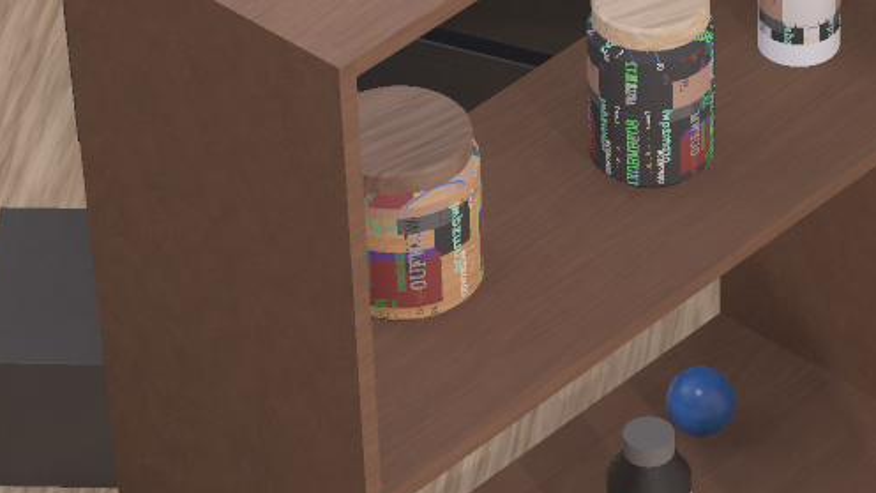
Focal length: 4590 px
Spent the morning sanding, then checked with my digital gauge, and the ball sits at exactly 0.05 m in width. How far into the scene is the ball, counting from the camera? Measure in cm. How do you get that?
Real size ≈ 5.0 cm (as stated)
Endpoints: (666, 401), (735, 401)
Size in the image = 735 - 666 = 69 px
Distance = focal length * real size / size in the image = 4590 * 5.0 / 69 = 332.6 cm
